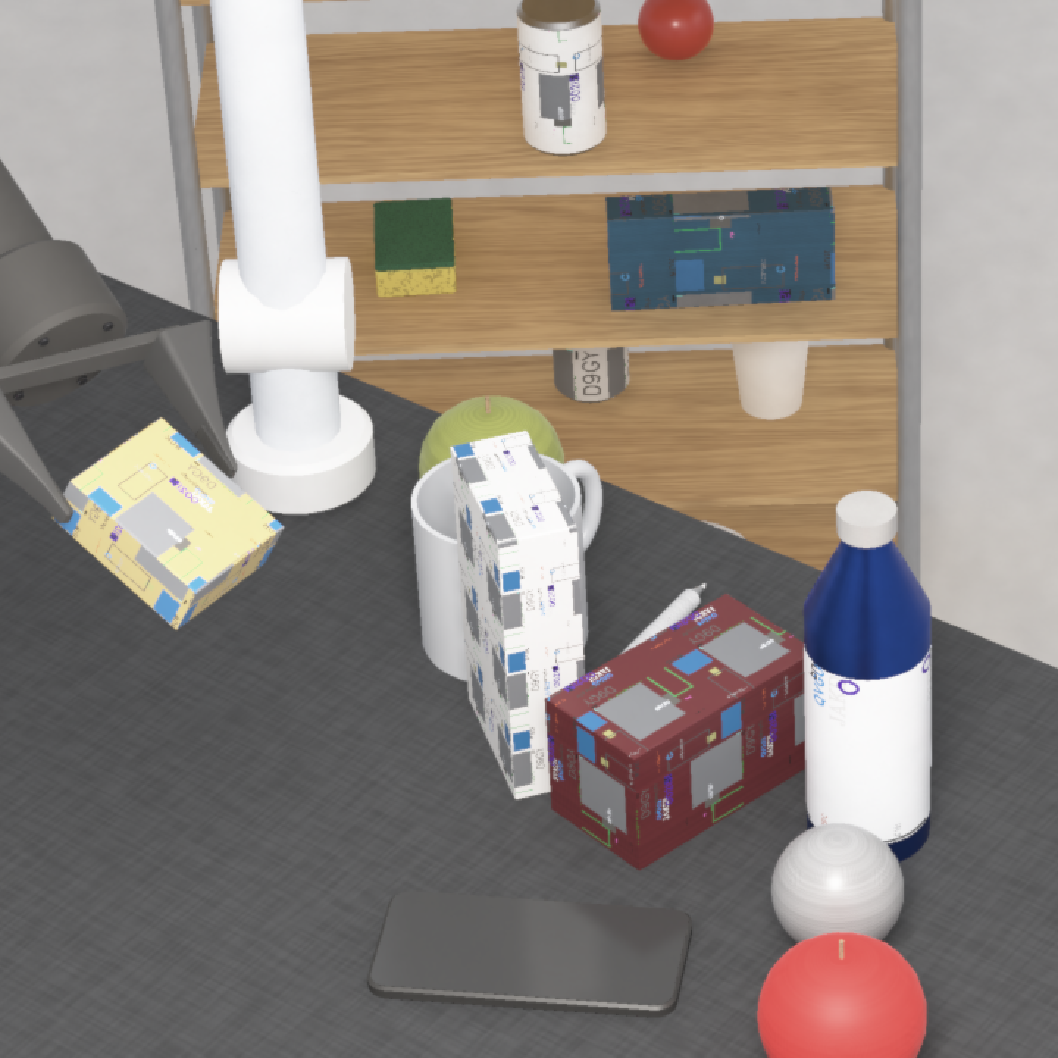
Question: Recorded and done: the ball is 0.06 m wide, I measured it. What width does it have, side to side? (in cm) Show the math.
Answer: True size = 6.0 cm (from the question)
There's nothing to calculate: the width is 6.0 cm.
